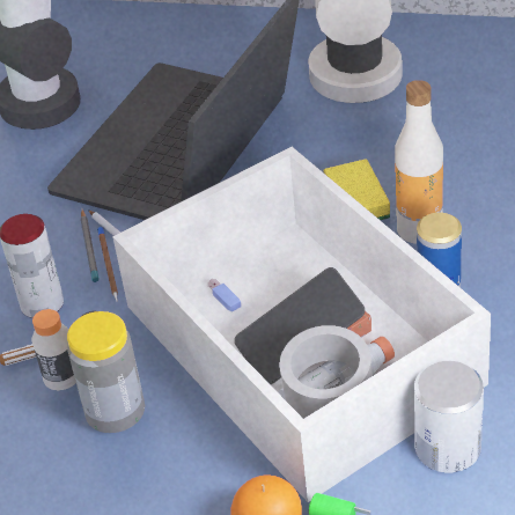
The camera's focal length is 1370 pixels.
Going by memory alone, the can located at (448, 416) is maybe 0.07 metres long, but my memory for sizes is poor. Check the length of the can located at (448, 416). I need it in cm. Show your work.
Distance ≈ 148.4 cm
Endpoints: (449, 360), (449, 472)
Span in pixels = 472 - 360 = 112 px
Physical span = distance * span in pixels / focal length = 148.4 * 112 / 1370 = 12.1 cm
